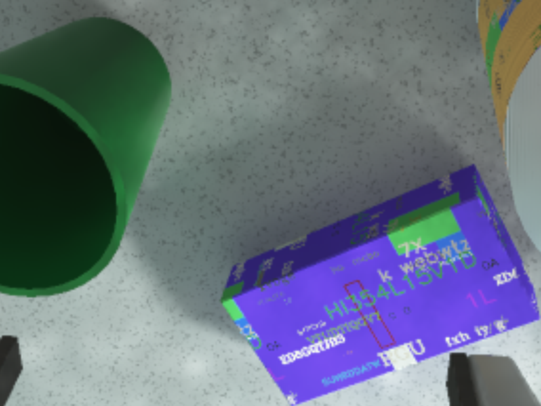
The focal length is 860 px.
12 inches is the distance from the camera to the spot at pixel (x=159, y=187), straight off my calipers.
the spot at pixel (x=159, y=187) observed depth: 12 inches
